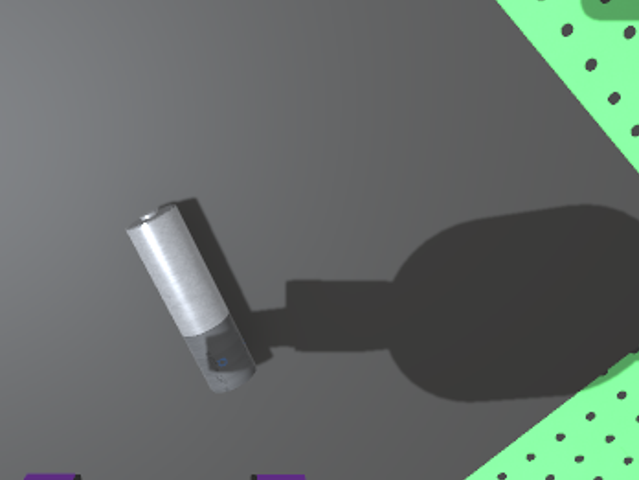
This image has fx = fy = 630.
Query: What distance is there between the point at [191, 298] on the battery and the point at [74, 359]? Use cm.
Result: 5.9 centimeters
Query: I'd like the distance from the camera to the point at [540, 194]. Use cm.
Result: 22.3 centimeters
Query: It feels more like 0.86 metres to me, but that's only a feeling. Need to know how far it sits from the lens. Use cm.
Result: 22.3 centimeters
